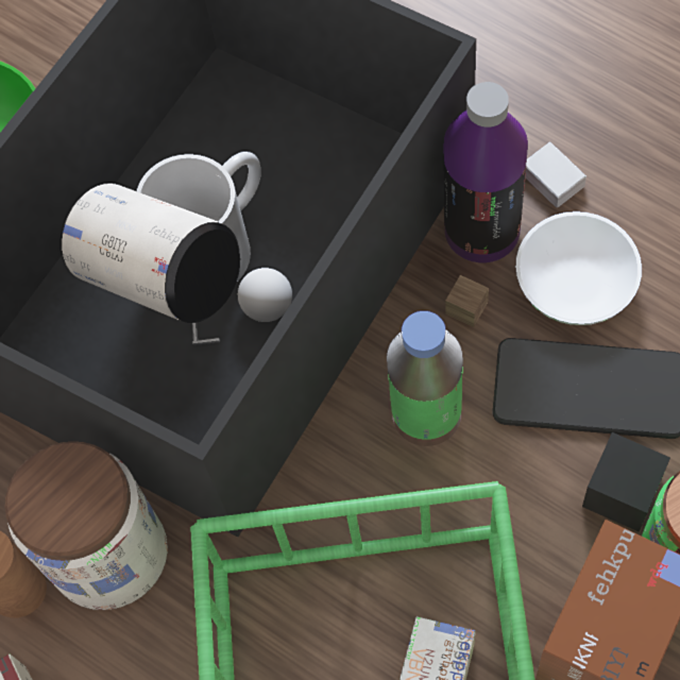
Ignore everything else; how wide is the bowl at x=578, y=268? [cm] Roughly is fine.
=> About 10cm.
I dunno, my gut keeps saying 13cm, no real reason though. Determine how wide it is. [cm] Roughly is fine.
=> About 10cm.
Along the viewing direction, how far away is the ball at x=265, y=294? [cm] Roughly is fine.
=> About 111cm.
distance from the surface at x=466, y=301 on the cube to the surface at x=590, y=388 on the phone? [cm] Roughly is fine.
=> About 12cm.
